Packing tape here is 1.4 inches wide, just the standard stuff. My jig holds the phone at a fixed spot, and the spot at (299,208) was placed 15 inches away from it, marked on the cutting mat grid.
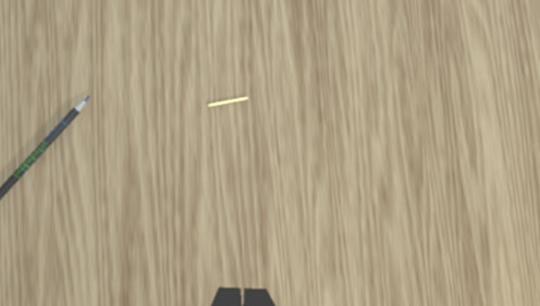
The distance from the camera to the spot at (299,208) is 15 inches.
